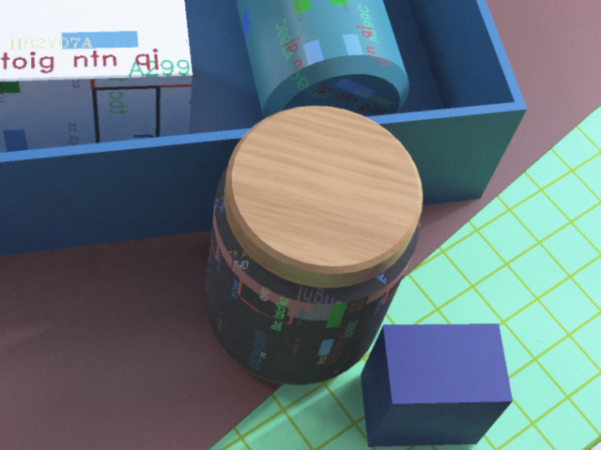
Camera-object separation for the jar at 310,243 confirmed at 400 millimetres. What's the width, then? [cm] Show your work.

Depth = 40.0 cm (given)
Edge pixels: (212, 235), (412, 256)
Span in pixels = √((412 − 212)² + (256 − 235)²) = 201 px
Focal length ≈ 1030 px
Actual span = depth × span in pixels ÷ focal length = 40.0 × 201 ÷ 1030 = 7.8 cm
